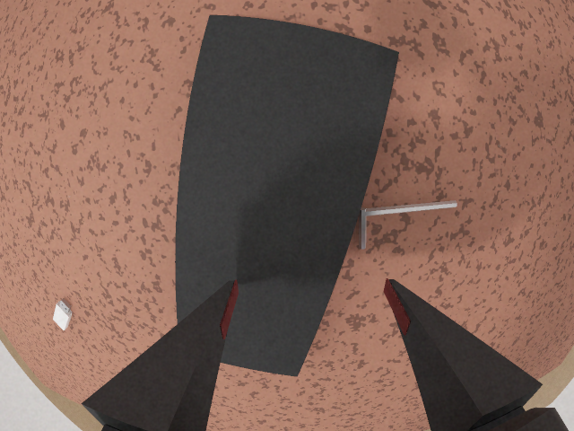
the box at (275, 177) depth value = 4.3 in
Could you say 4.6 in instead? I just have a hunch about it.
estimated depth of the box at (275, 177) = 4.3 in
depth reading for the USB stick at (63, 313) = 6.8 in
